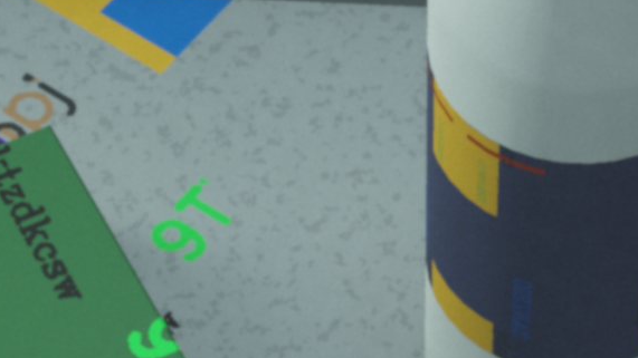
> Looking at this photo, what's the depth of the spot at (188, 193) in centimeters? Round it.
Around 85 cm
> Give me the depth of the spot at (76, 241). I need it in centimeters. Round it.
Around 80 cm
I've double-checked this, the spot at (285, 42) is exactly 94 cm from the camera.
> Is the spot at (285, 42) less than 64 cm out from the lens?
No
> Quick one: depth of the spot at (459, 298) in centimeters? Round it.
Around 83 cm
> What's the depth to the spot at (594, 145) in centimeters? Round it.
Around 76 cm
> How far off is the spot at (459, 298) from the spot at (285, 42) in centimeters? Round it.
Around 14 cm
